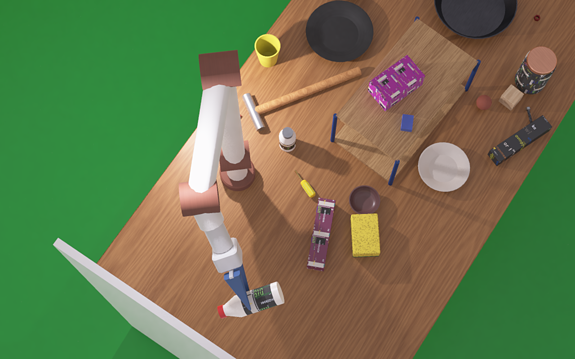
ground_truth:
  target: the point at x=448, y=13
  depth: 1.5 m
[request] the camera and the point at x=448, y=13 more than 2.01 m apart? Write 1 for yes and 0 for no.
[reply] 0
